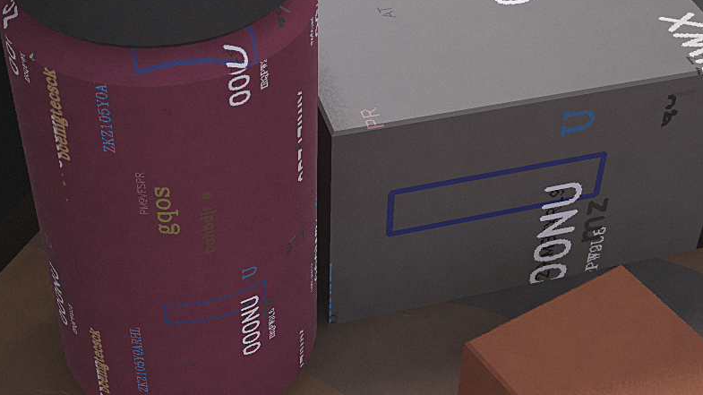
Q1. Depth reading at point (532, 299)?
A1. 31.9 cm.

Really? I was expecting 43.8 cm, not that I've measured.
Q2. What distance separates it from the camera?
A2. 31.9 cm.

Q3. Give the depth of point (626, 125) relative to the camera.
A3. 29.3 cm.

